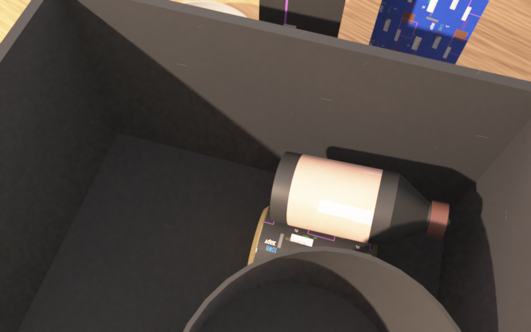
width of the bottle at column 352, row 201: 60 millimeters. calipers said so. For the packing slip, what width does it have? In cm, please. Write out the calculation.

Actual size = 6.0 cm (given)
There's nothing to calculate: the width is 6.0 cm.
